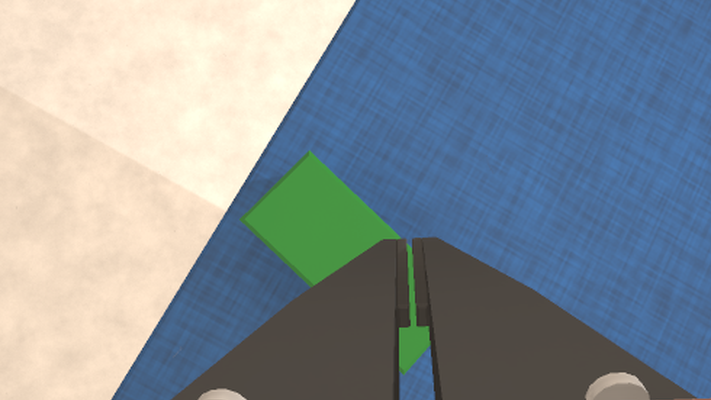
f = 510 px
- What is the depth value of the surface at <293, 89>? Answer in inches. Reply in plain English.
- Approximately 40.6 inches.
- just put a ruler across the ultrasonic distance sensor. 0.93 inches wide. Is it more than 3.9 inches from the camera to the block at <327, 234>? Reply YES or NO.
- YES
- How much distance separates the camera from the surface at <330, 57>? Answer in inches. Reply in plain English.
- I'd say 8.1 inches.
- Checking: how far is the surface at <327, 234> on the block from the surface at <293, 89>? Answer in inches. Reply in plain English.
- Straight line: 36 inches.
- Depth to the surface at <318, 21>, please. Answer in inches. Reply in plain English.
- The camera is 41.2 inches from the surface at <318, 21>.
